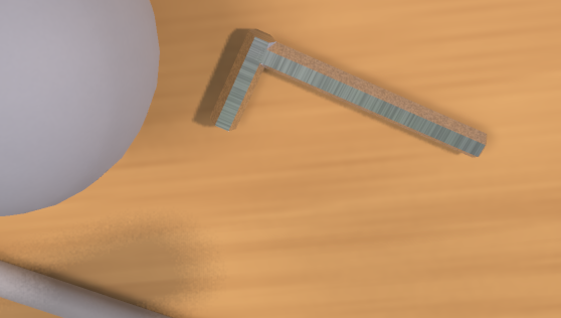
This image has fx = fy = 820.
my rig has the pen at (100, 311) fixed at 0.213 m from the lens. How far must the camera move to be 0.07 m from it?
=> Going by the figure you gave, it's 0.143 m.
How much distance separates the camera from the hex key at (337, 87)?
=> That's 0.186 m.
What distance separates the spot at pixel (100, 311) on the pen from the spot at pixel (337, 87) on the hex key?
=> Straight line: 0.087 m.
